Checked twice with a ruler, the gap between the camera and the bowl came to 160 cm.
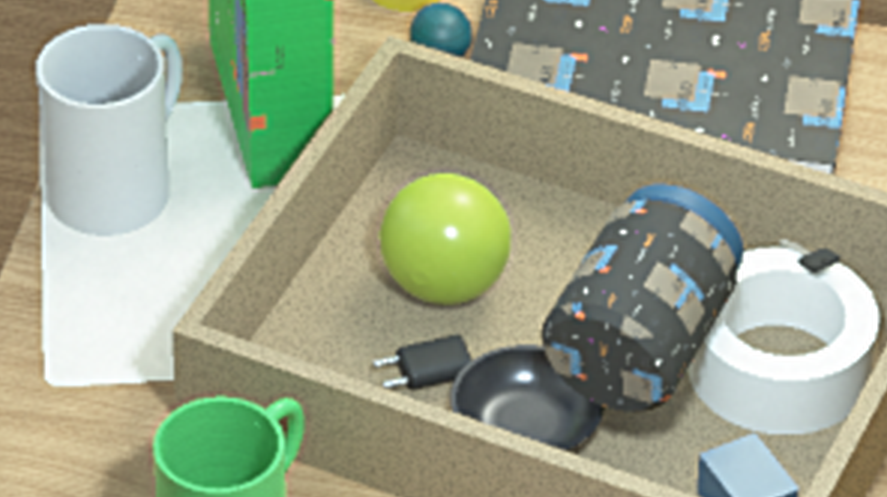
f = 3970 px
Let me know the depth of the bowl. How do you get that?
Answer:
Depth = 160.0 cm (as stated)
So the depth is 160.0 cm.
